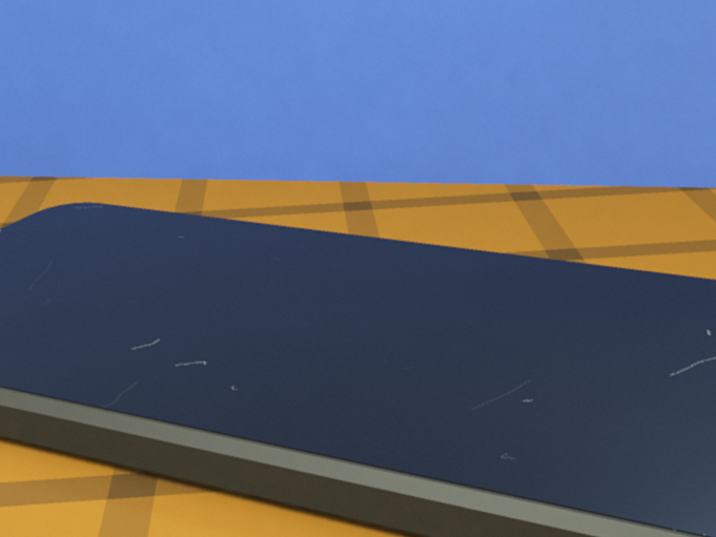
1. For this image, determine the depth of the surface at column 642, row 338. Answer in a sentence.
The z-distance from the camera to the surface at column 642, row 338 is 17.2 centimeters.
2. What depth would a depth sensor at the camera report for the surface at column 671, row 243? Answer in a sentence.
The surface at column 671, row 243 sits 23.2 centimeters from the camera.
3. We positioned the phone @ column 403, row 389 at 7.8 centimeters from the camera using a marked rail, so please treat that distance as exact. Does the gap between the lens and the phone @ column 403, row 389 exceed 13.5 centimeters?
No.
